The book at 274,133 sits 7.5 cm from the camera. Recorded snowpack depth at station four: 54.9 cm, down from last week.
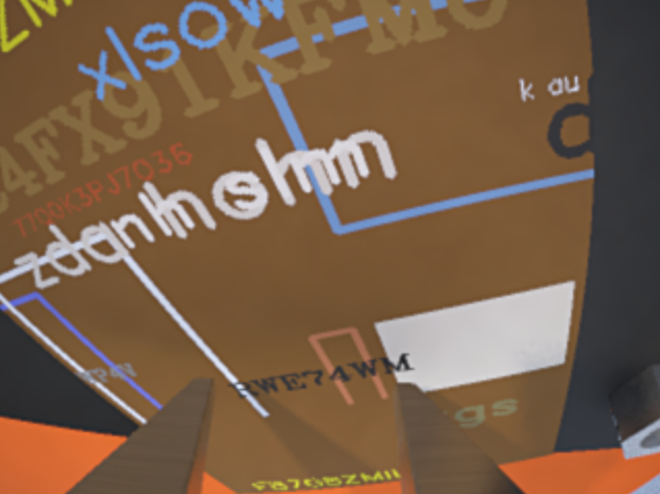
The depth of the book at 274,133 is 7.5 cm.
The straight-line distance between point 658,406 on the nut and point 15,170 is 19.7 cm.
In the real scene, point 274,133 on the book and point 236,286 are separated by 3.8 cm, point to point.
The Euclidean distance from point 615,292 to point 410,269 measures 6.7 cm.
